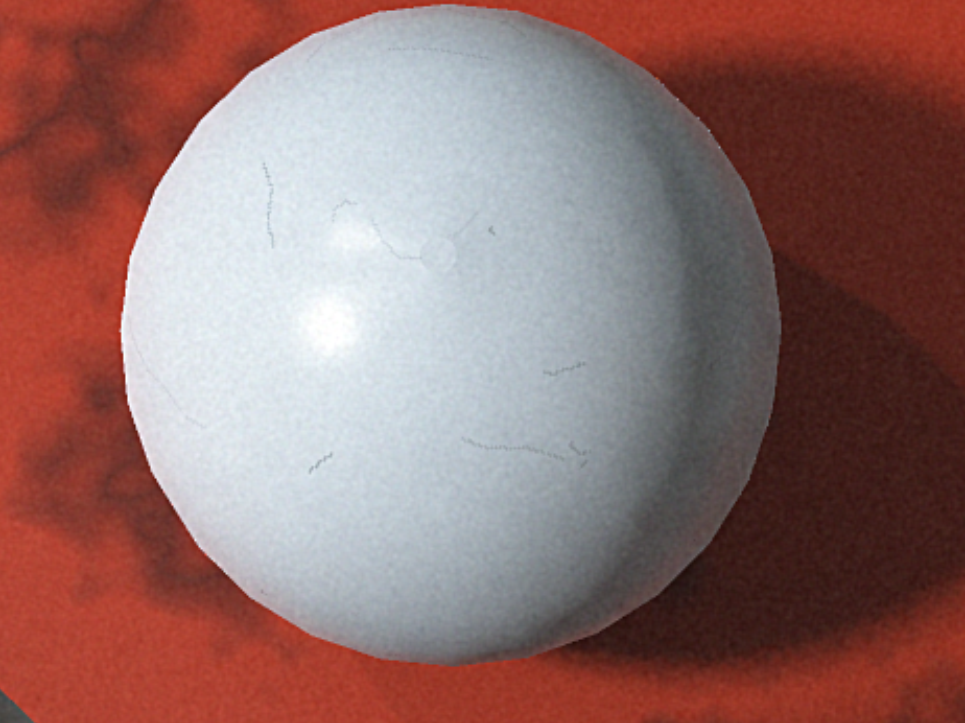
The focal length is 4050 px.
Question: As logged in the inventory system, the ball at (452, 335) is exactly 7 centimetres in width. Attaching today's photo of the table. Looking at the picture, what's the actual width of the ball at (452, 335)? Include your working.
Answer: True size ~ 7.0 cm (as stated)
So the width is 7.0 cm.
